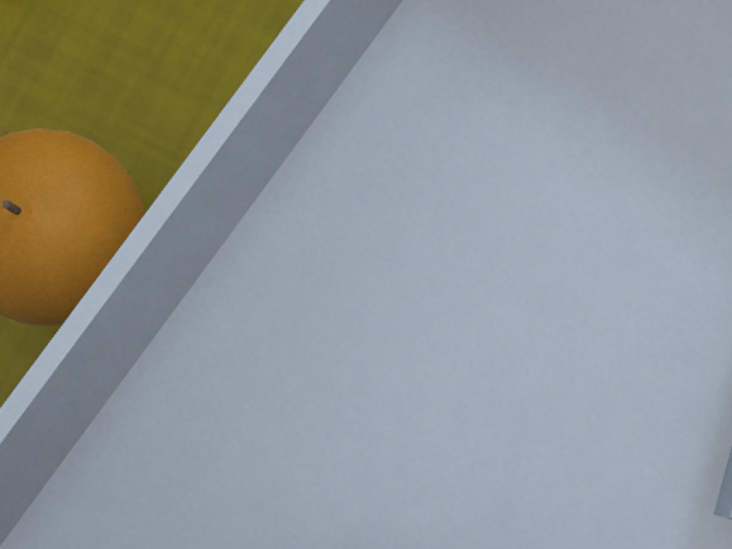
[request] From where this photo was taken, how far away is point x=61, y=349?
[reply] Approx. 390 mm
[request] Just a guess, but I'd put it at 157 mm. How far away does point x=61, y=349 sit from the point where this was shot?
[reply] Approx. 390 mm
